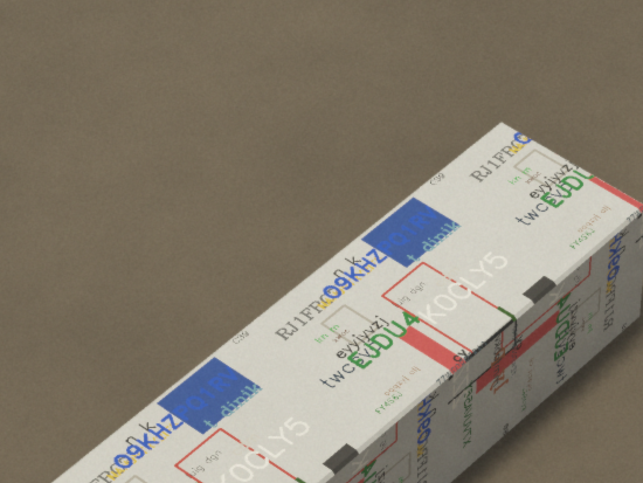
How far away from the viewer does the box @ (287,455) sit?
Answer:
Its depth is about 710 mm.
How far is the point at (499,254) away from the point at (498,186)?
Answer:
approx 22 mm
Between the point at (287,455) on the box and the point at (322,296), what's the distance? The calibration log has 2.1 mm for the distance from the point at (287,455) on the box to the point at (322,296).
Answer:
It looks closer to 48 mm, so I'd double-check that 2.1 mm.
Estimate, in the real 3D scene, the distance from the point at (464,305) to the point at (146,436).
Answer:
About 80 mm.
